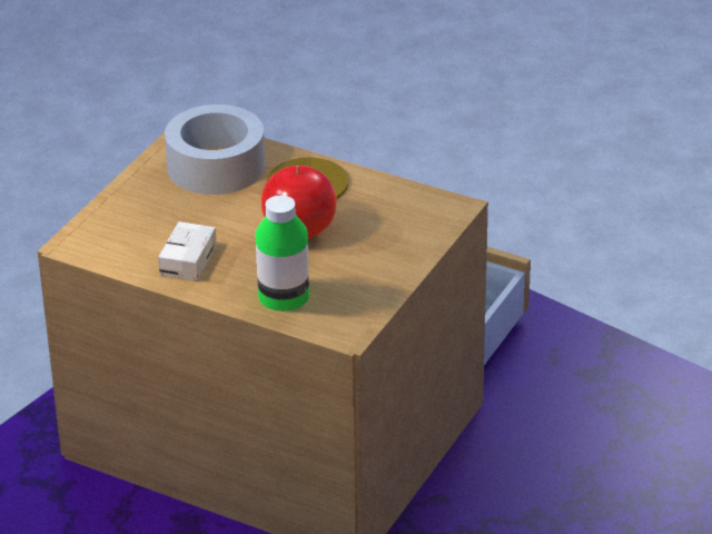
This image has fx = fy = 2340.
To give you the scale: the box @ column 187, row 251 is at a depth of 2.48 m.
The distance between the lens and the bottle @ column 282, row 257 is 2.4 m.
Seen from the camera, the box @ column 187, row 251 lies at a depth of 2.48 m.
